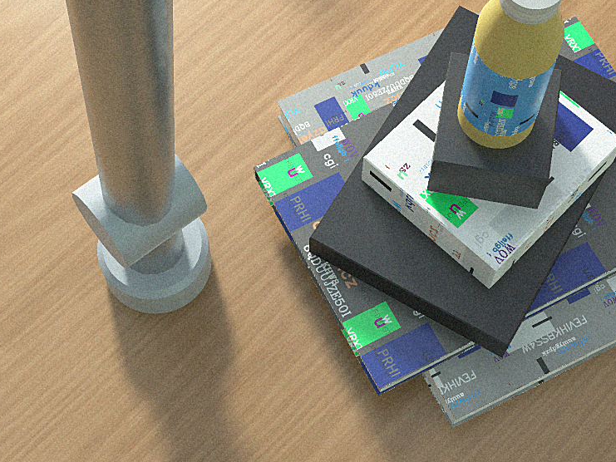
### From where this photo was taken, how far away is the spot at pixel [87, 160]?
33.8 inches

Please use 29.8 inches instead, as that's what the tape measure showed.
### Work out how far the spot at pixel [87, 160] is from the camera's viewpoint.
29.8 inches

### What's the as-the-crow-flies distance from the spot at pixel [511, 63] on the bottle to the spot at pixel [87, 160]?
11.8 inches

